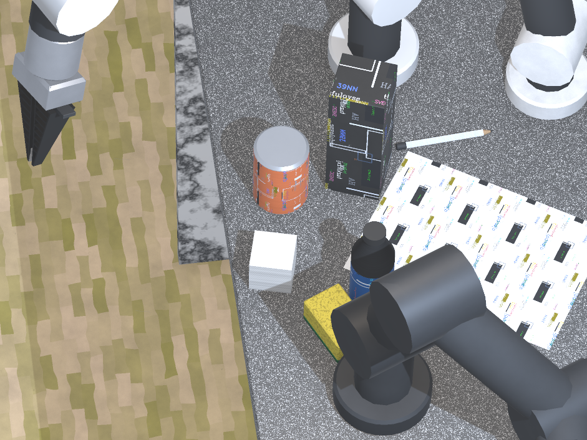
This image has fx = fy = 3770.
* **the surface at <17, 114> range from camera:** 20.2 ft.
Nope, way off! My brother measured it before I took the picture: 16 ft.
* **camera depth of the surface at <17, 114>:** 16 ft.
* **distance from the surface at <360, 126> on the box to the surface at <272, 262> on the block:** 0.6 ft.
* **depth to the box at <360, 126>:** 12.8 ft.
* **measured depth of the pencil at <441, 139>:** 13.3 ft.
